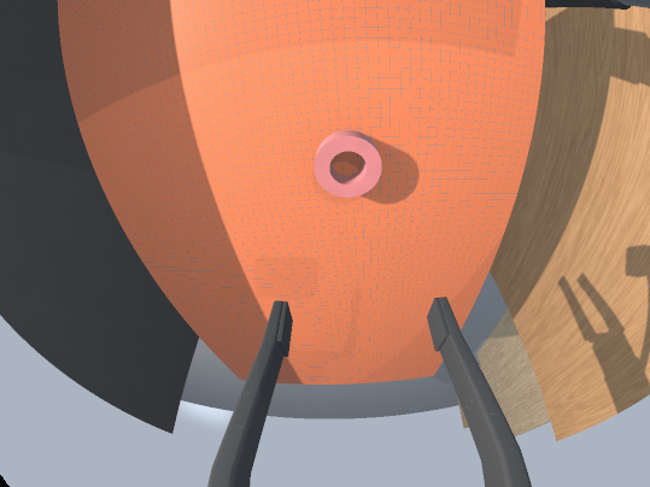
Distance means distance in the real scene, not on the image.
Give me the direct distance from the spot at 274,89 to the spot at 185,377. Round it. 79 cm
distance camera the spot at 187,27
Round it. 15 cm
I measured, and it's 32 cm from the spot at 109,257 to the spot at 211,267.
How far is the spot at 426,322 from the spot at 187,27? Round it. 49 cm
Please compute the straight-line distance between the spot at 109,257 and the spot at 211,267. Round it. 32 cm
